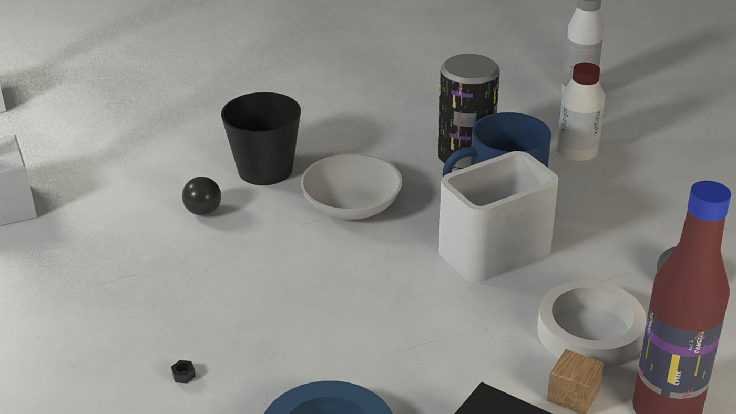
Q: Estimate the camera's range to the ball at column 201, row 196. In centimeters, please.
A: 120.4 cm
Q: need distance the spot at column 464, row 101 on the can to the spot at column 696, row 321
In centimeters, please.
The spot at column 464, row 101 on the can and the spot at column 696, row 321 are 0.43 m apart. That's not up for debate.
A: 43 cm
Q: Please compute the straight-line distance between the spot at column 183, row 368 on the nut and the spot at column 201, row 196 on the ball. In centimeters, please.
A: 23.4 cm
